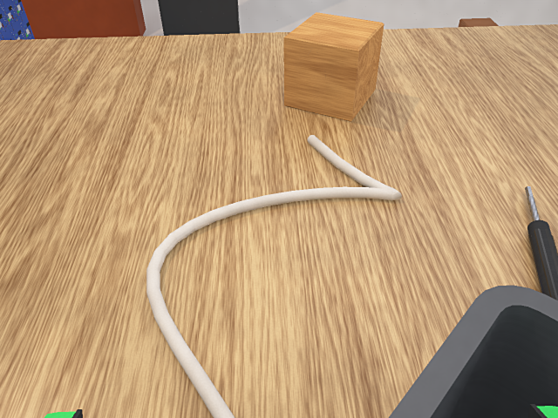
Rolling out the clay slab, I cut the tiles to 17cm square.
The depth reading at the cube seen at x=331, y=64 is 34cm.
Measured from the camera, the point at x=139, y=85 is 41cm away.
